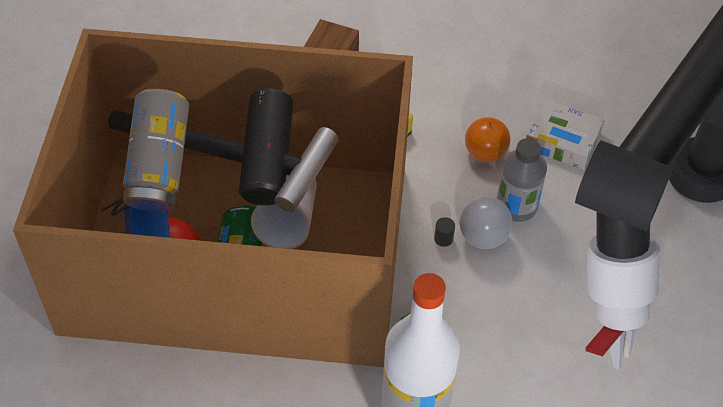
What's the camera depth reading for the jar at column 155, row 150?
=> 50.2 inches
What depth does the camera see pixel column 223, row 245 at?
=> 46.7 inches
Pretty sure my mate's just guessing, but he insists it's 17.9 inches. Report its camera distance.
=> 46.7 inches
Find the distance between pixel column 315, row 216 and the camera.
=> 58.2 inches
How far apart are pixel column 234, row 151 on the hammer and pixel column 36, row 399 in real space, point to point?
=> 14.5 inches
